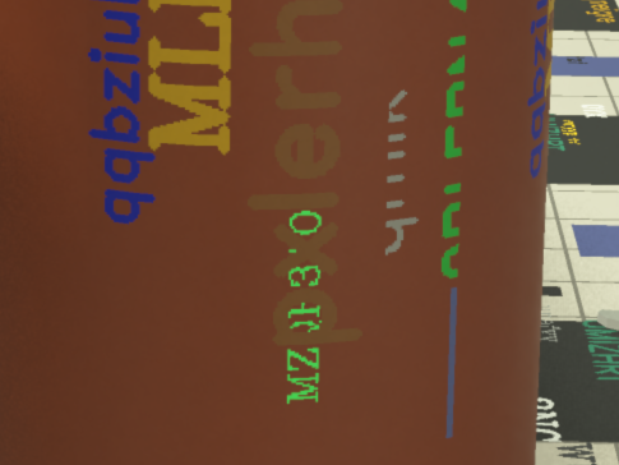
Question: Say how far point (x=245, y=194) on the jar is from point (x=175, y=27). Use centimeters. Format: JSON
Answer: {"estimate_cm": 2.2}

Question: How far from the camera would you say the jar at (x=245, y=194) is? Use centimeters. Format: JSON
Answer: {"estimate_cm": 32.9}

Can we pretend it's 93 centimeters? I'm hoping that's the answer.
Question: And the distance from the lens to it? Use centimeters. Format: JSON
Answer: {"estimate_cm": 32.9}

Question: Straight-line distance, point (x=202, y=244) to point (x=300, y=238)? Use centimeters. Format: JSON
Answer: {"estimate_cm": 1.2}

